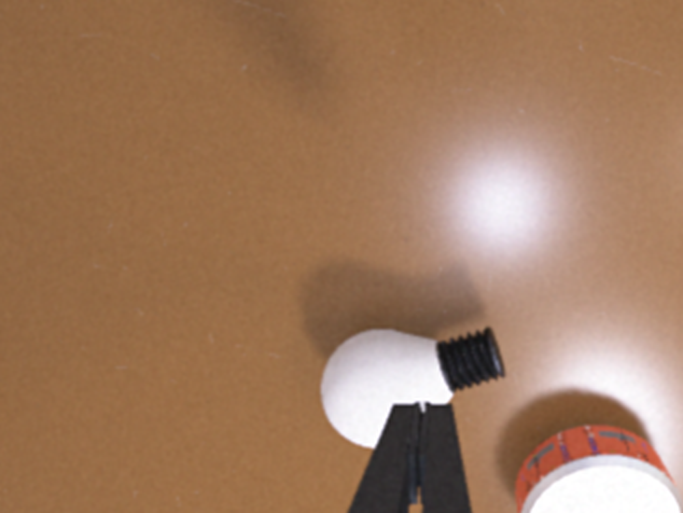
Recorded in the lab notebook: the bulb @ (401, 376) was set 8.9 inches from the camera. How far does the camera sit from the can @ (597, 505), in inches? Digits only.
9.2
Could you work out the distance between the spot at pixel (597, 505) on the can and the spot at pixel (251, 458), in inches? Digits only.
7.6
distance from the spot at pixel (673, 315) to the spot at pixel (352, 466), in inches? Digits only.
7.7
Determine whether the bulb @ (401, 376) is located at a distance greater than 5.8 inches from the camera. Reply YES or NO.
YES.
